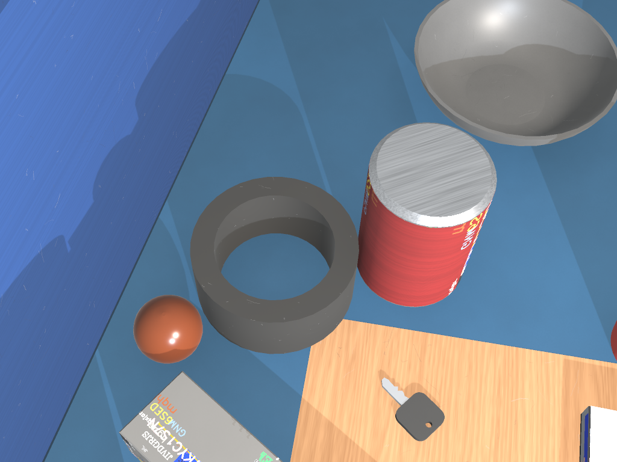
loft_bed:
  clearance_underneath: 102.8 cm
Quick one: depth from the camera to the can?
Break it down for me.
True span ≈ 7.1 cm
Edges: (364, 192), (477, 236)
Span in the image = √((477 − 364)² + (236 − 192)²) = 121 px
Focal length ≈ 800 px
Depth = focal length × true span / span in the image = 800 × 7.1 / 121 = 46.9 cm
